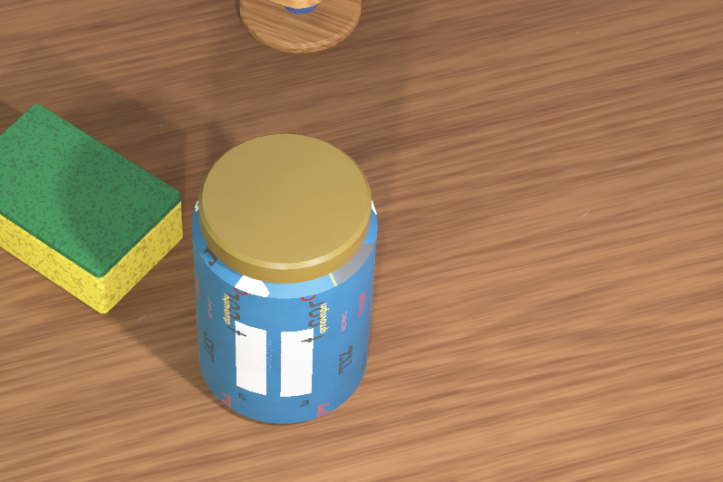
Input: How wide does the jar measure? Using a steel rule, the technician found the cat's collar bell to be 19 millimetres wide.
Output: 85 millimetres
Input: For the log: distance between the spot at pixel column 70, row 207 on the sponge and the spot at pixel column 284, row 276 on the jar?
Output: 181 millimetres
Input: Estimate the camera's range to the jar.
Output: 922 millimetres
